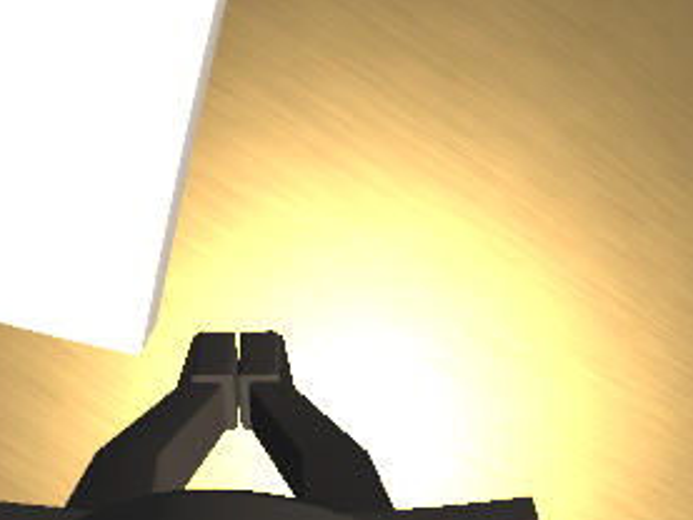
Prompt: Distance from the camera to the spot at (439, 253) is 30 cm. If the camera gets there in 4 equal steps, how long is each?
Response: 7.5 cm

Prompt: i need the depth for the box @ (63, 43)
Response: about 19.5 cm

